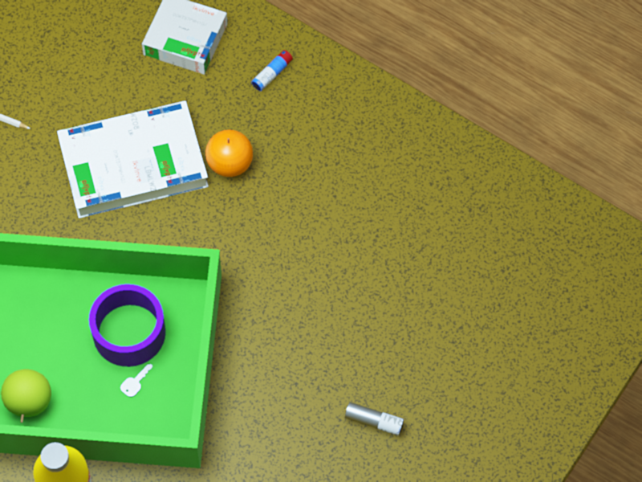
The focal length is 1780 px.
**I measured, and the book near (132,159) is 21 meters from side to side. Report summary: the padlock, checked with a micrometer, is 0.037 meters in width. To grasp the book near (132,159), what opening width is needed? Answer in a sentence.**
I think there's been a mix-up: it looks like 0.12 meters, not 21 meters.

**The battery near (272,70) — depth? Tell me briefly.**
Close to 2.39 meters.

